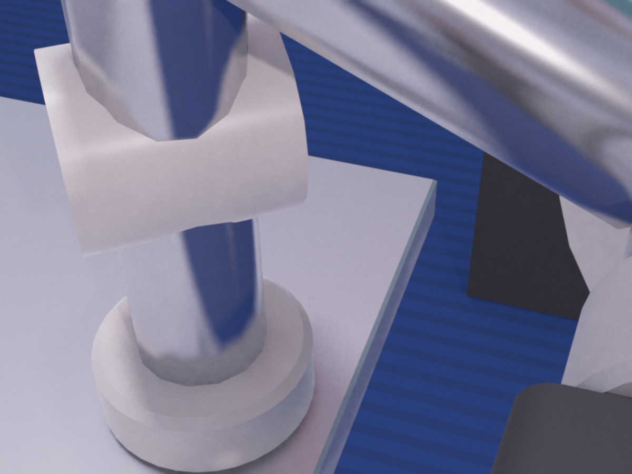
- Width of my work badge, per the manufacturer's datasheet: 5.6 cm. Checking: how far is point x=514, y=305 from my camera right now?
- It's 146 cm away.
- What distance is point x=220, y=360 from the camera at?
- It's 37.4 cm away.
